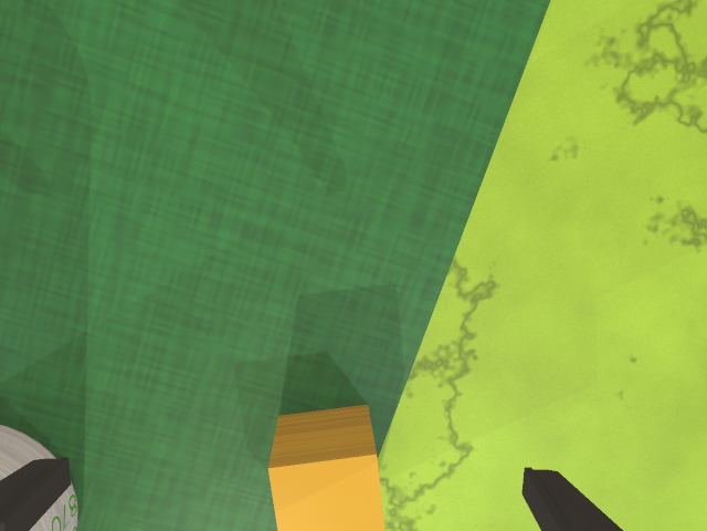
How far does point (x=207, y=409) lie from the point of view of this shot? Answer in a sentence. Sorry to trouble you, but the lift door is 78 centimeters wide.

That's 19.7 centimeters.

